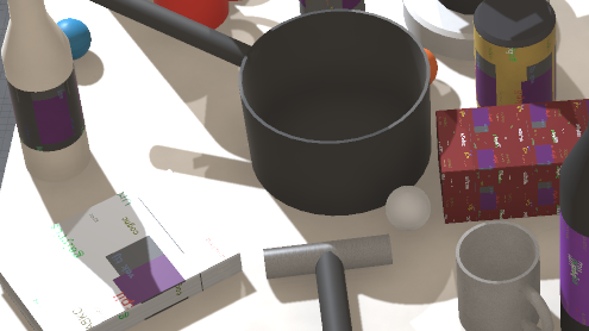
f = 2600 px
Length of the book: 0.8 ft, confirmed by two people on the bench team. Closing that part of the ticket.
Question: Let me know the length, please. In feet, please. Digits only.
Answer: 0.8

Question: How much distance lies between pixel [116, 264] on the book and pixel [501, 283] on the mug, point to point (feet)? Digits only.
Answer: 1.5

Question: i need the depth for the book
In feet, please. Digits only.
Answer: 9.7

